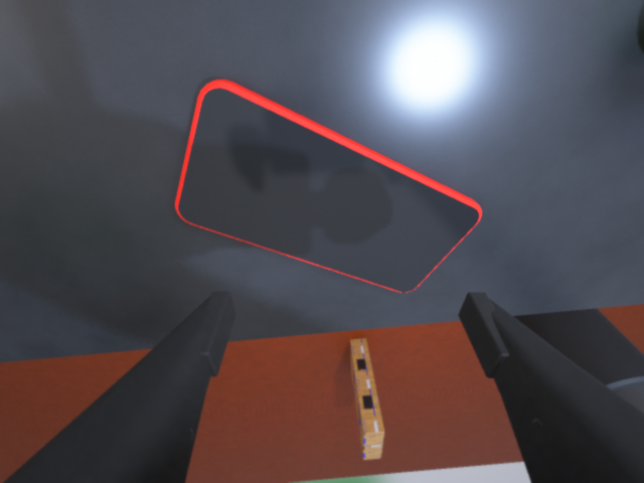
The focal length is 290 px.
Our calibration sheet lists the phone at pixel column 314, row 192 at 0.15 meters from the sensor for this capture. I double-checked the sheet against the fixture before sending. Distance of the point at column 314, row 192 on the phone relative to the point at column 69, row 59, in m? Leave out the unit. 0.113
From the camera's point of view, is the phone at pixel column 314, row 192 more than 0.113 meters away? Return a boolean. true
